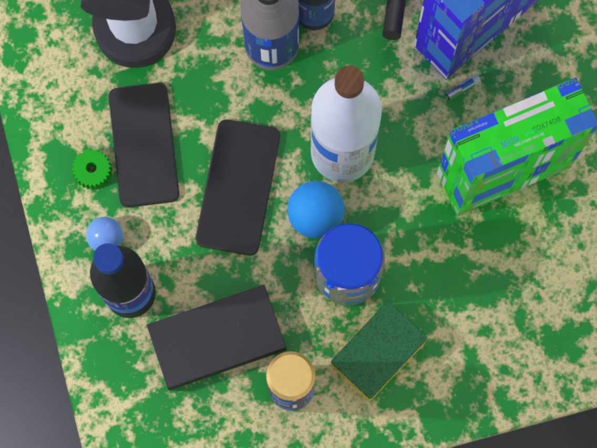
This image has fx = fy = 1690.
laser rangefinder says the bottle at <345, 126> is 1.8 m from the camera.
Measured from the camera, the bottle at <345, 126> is 1.8 m away.
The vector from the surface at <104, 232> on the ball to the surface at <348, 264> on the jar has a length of 0.3 m.
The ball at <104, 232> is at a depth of 2 m.
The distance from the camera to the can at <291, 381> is 1.8 m.
